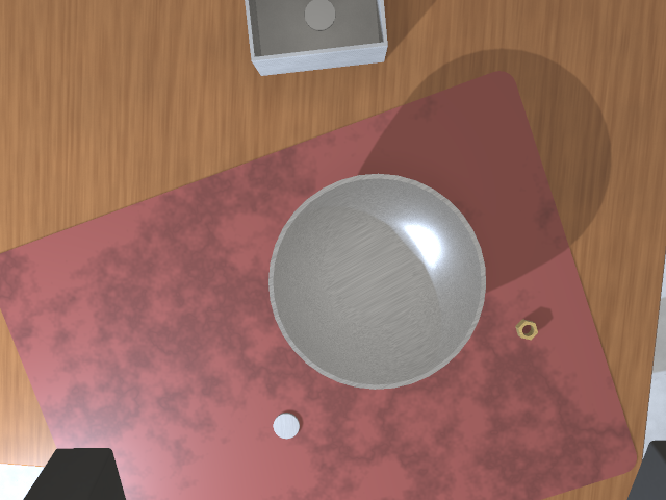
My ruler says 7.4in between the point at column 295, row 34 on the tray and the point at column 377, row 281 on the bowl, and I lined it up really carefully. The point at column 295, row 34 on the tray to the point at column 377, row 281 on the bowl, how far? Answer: 7.4in
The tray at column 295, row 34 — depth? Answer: 14in
